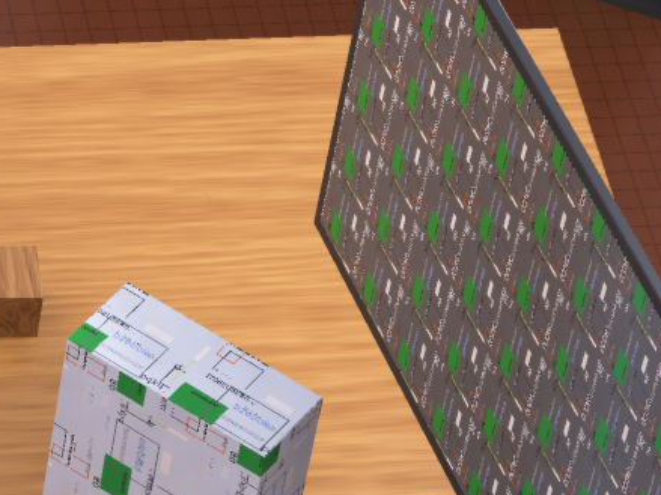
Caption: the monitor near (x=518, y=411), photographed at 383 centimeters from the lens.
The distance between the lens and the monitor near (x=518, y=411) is 383 centimeters.
